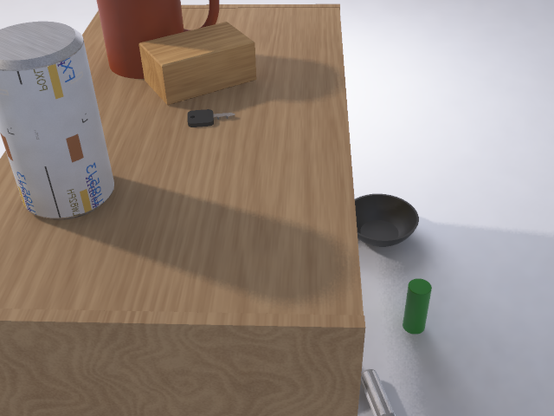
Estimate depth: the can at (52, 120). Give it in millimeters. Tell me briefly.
Its depth is about 416 mm.

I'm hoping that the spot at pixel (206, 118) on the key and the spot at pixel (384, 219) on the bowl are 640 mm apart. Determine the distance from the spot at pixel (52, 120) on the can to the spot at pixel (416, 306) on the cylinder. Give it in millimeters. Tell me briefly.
Around 477 mm, point to point.

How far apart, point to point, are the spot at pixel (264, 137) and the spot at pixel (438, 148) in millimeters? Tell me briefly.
roughly 605 mm

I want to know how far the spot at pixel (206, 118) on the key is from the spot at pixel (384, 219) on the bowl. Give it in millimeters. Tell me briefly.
Straight line: 438 mm.

